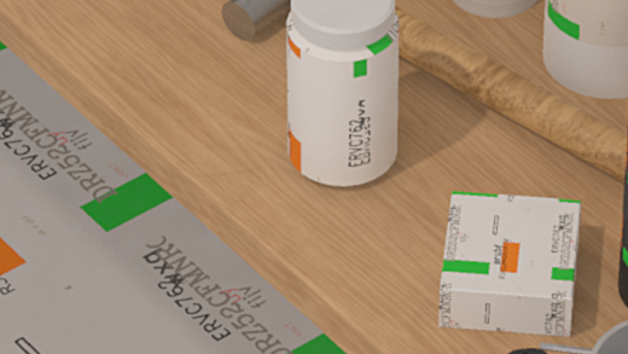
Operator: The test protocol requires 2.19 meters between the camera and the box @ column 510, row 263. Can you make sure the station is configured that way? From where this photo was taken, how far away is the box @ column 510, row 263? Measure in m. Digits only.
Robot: 2.29
